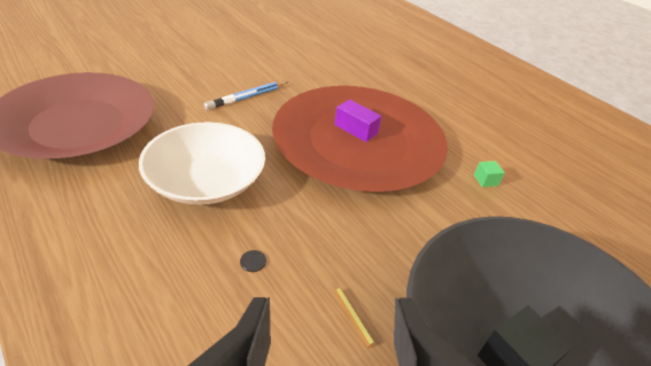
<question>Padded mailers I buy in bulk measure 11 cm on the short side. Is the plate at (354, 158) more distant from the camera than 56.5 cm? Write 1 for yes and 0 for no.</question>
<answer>0</answer>
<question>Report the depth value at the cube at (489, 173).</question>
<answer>That's 43.6 cm.</answer>
